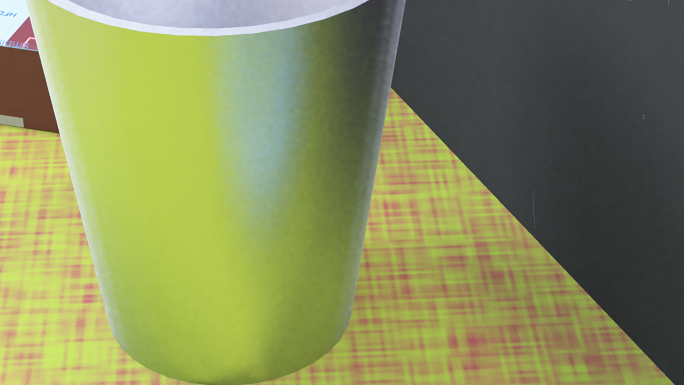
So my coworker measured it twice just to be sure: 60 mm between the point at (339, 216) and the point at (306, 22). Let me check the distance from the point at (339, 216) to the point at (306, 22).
You said it's 60 mm.

